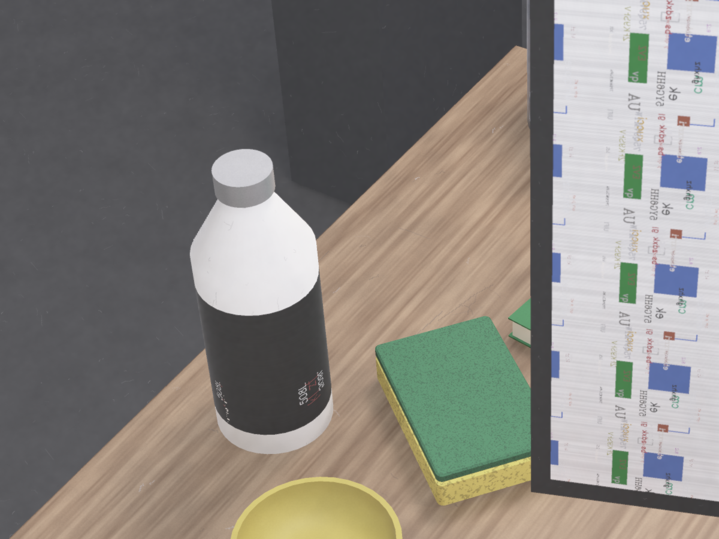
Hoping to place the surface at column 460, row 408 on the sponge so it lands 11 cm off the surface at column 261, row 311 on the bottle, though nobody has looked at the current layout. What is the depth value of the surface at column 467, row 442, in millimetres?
936
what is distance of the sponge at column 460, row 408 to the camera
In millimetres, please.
955
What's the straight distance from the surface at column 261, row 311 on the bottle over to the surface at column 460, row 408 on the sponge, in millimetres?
125
